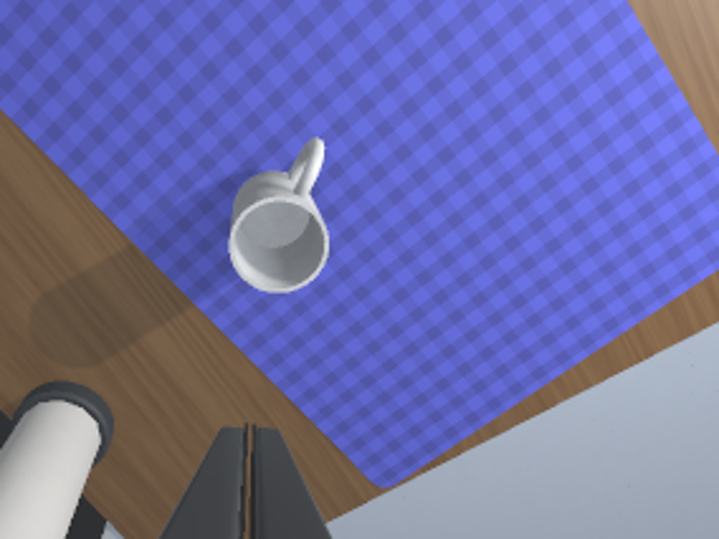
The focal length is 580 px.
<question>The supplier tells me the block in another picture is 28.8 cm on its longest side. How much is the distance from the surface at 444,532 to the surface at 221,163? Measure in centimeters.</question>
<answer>about 164.7 cm</answer>
